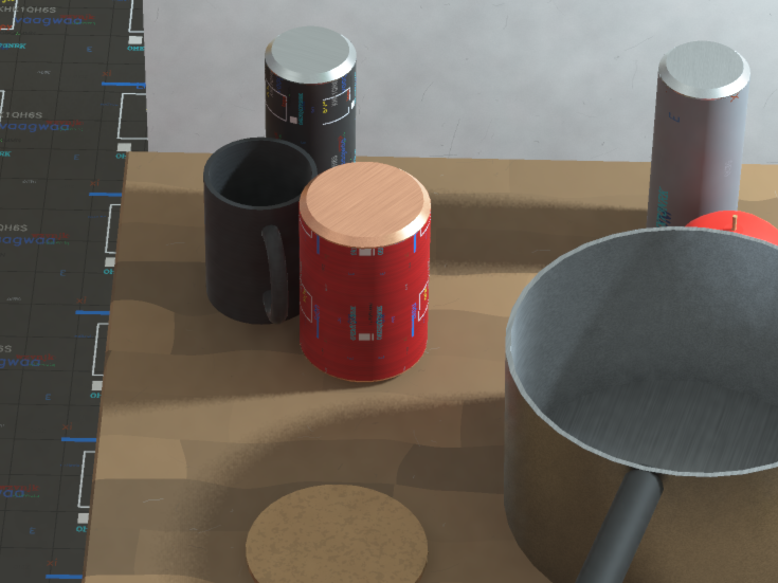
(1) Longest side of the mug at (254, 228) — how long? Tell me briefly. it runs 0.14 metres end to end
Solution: The true length of the mug at (254, 228), not its pixel size, is 0.14 metres.
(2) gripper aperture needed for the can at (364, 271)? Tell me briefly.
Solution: The true width of the can at (364, 271) is 0.09 metres.
